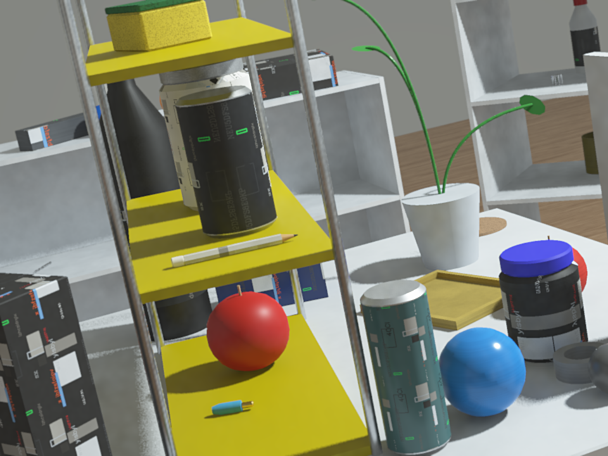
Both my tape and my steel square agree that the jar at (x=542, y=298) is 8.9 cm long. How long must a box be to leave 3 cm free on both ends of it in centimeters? 14.9
